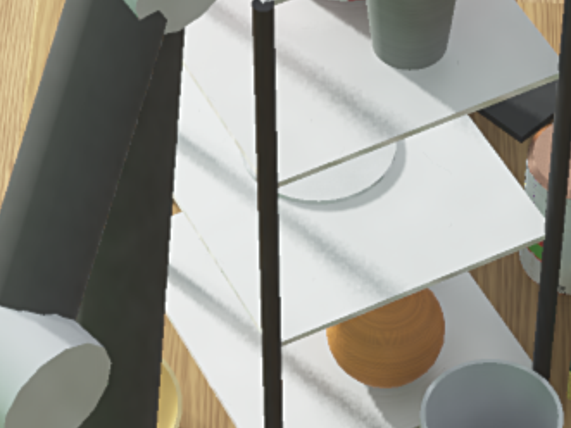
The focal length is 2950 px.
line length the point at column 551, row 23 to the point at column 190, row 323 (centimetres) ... 39
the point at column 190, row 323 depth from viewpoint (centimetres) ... 203
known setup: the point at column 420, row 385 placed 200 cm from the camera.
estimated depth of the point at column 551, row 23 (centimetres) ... 223
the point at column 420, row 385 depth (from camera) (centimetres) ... 200
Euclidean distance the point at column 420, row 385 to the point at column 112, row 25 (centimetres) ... 62
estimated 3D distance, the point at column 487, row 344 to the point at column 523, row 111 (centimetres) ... 22
